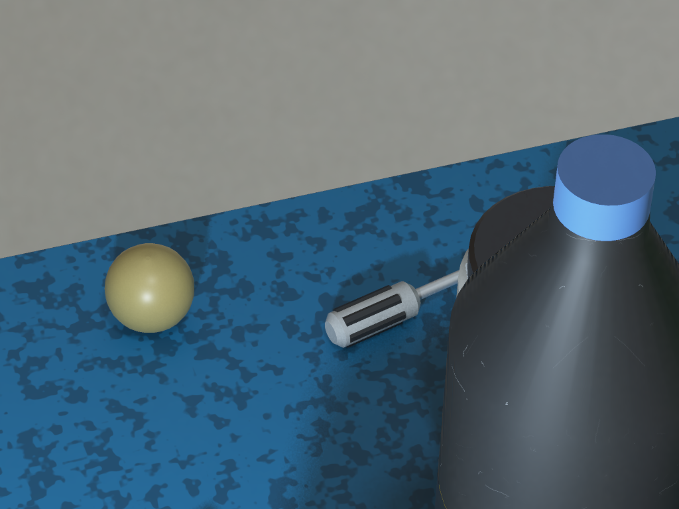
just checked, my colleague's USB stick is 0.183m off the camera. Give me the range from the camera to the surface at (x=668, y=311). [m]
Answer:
0.792 m.
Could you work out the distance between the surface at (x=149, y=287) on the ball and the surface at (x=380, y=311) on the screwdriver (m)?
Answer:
0.103 m.
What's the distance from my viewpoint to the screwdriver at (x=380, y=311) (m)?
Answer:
1.114 m.
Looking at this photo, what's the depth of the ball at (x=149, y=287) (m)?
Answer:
1.096 m.
